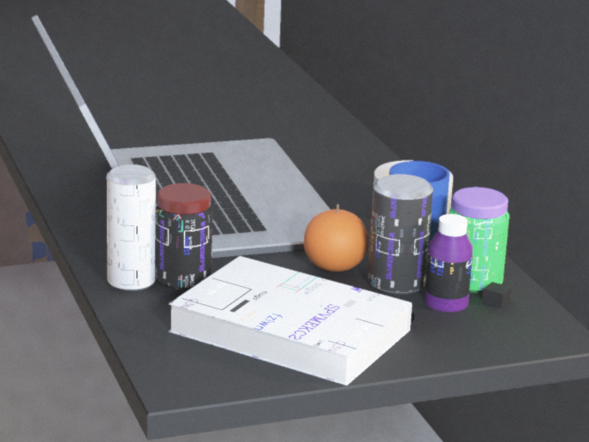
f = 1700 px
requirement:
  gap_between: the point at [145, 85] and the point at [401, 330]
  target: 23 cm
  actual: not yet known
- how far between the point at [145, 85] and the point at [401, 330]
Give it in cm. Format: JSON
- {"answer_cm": 86}
